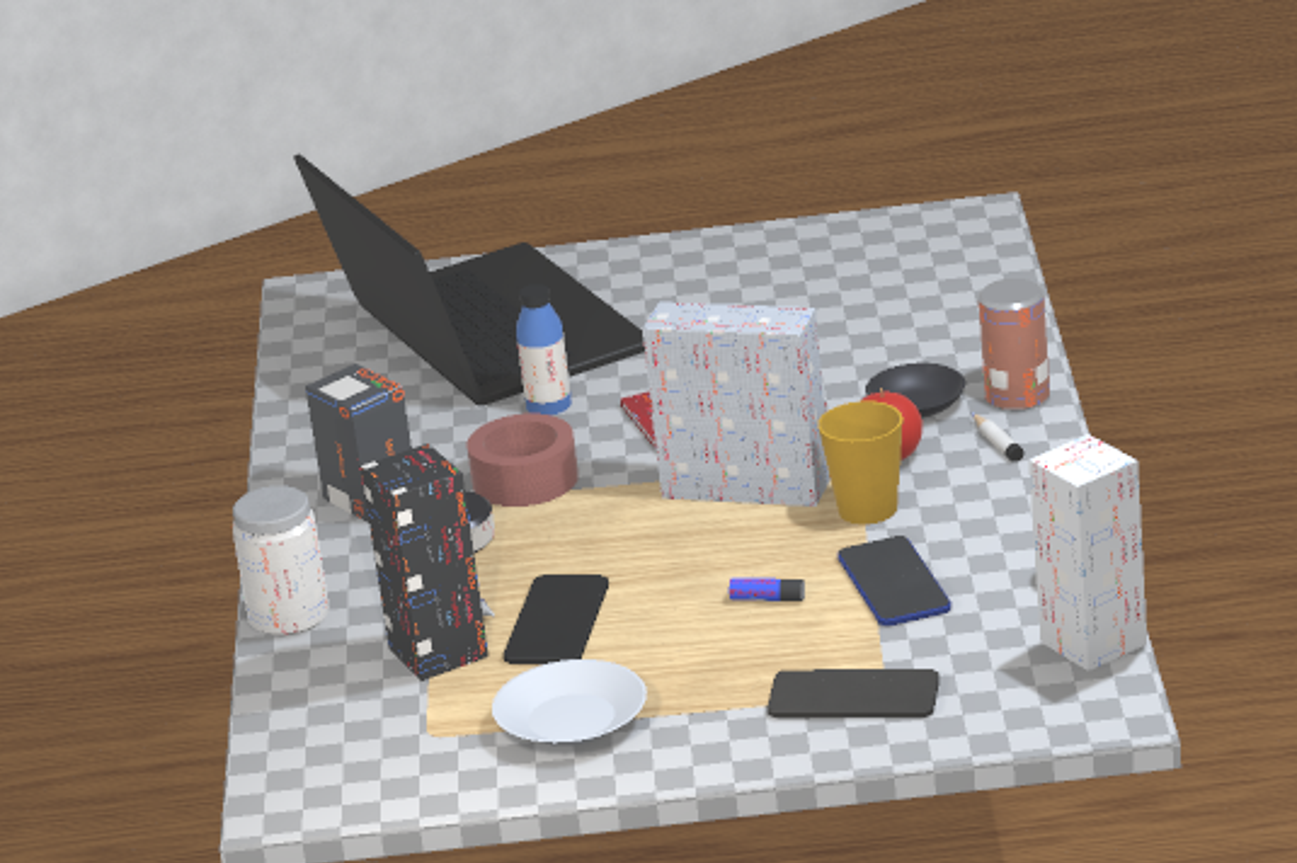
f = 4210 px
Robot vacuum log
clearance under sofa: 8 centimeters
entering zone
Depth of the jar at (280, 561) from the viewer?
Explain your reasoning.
Actual size ≈ 14.2 cm
Edges: (267, 487), (291, 633)
Apparent size = √((291 - 267)² + (633 - 487)²) = 148 px
Distance from the camera = focal length × actual size / apparent size = 4210 × 14.2 / 148 = 403.9 cm
